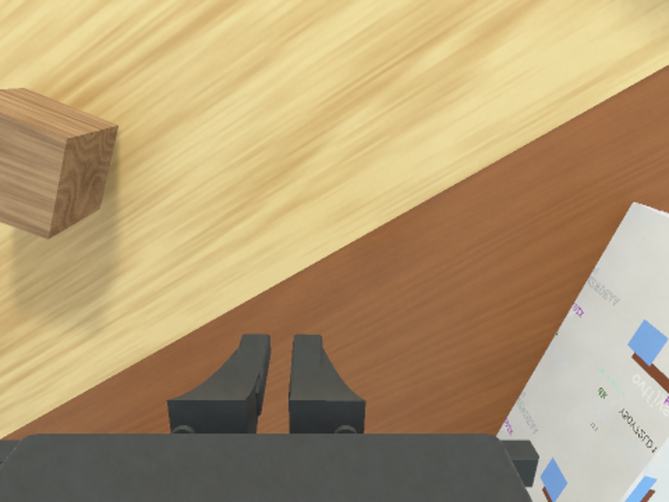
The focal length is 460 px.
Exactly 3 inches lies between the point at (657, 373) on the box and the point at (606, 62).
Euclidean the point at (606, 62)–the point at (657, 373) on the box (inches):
3
